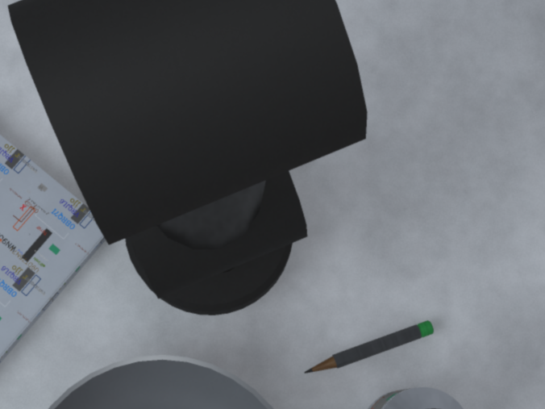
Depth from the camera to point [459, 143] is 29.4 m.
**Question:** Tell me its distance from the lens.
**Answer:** That 29.4 m doesn't fit this picture. I'd estimate 29.4 inches.

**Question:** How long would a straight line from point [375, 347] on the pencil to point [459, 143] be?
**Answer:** 6.1 inches

